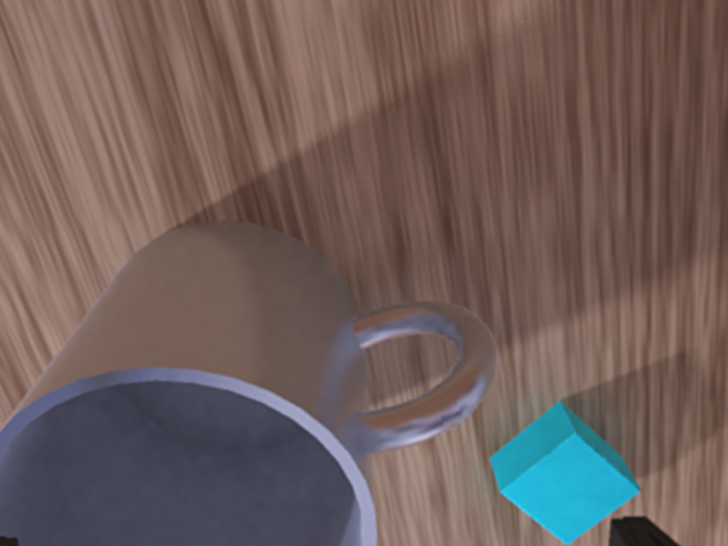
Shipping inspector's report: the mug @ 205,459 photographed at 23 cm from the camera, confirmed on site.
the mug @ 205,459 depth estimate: 23 cm
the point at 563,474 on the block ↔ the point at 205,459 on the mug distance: 12 cm
